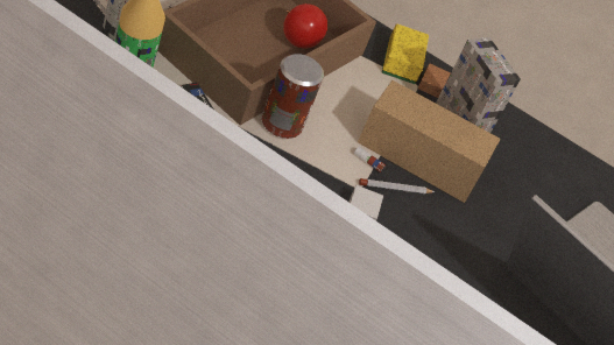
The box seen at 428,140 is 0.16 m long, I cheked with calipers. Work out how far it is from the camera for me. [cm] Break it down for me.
Actual size = 16.0 cm (your figure)
Edge pixels: (372, 110), (482, 170)
Apparent size = √((482 − 372)² + (170 − 110)²) = 125 px
Focal length ≈ 1100 px
Depth = focal length × actual size ÷ apparent size = 1100 × 16.0 ÷ 125 = 140.8 cm
